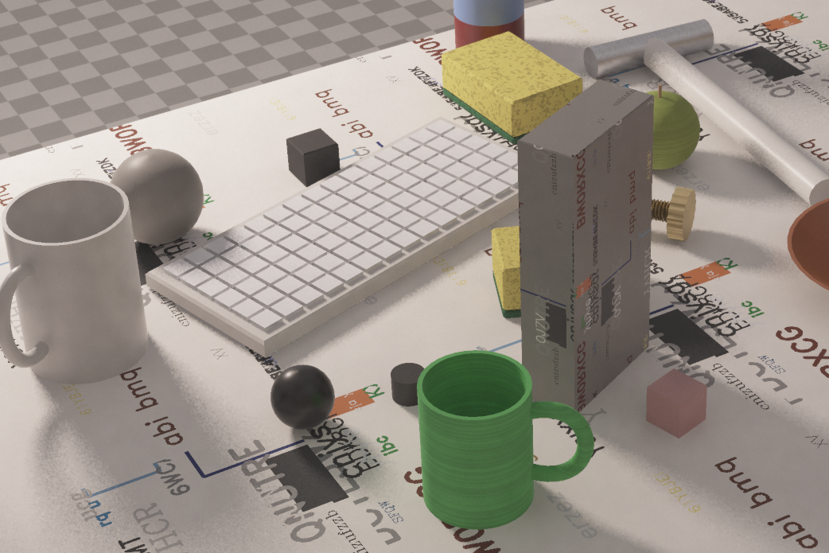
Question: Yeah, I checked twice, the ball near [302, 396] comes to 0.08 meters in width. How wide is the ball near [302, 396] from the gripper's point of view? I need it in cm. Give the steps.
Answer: True size ≈ 8.0 cm (from the question)
Answer: 8.0 cm
